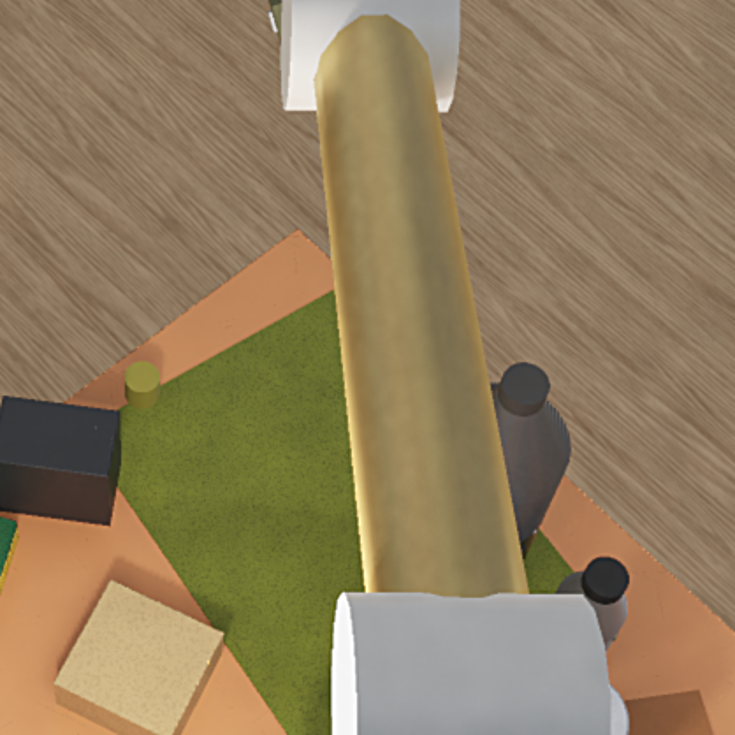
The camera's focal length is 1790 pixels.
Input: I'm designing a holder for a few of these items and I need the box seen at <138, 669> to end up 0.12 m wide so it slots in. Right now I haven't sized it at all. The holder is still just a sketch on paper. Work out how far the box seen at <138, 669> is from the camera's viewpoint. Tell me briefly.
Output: Approximately 1.29 m.
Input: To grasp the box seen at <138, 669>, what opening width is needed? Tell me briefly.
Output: Just about 0.1 m.
